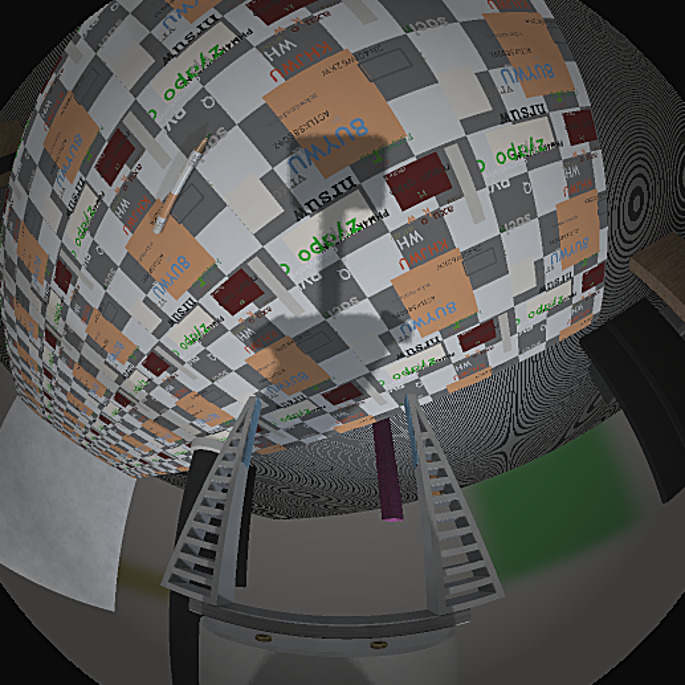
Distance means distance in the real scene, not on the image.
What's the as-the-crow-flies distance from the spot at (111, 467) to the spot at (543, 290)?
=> roughly 1262 mm
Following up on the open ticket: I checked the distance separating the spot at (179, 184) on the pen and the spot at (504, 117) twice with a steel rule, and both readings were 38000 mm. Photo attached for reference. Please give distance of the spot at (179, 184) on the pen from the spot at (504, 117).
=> About 224 mm, going by the photo. Is 38000 mm a typo?
